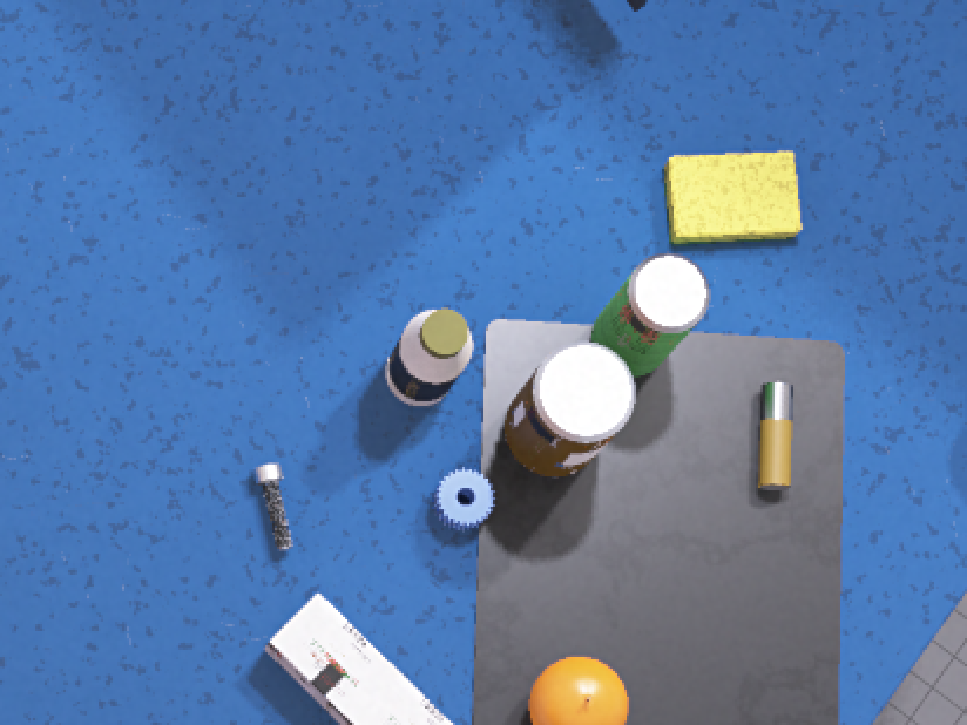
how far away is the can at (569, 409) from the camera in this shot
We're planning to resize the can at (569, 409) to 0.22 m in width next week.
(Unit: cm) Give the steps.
Physical span ≈ 6.3 cm
Opposite edges: (532, 375), (604, 442)
Span in pixels = √((604 - 532)² + (442 - 375)²) = 98 px
Focal length ≈ 3560 px
Distance = focal length · physical span / span in pixels = 3560 · 6.3 / 98 = 228.9 cm
